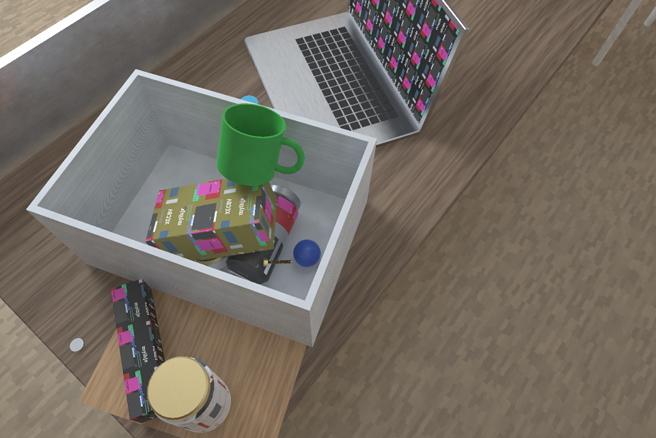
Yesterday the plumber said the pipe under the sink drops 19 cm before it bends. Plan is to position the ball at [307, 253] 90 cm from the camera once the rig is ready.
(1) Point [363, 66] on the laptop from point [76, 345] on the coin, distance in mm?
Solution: 699 mm.
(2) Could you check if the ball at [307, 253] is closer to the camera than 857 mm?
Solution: Yes.
